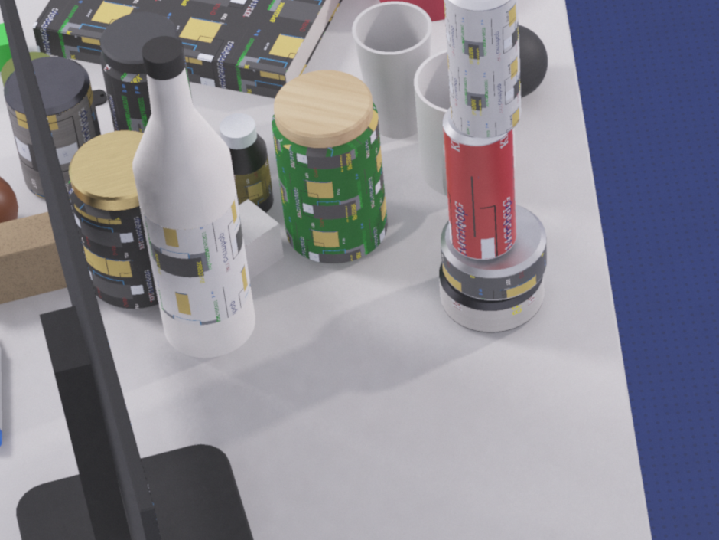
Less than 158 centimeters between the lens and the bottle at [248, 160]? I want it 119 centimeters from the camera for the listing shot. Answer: nope
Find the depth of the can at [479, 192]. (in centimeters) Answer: 186 centimeters
